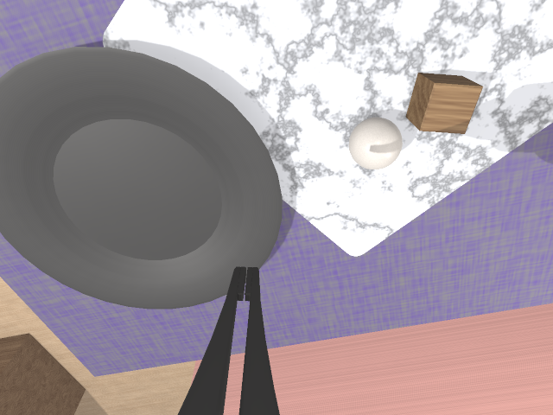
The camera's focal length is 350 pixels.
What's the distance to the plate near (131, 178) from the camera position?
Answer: 10.8 inches
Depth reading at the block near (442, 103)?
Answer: 8.6 inches
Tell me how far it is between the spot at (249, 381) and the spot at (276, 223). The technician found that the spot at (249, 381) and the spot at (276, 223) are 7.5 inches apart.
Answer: 7.5 inches
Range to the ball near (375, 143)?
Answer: 9 inches
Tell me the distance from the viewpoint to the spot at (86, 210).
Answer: 11.5 inches
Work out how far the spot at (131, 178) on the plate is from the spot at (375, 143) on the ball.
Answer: 7.4 inches
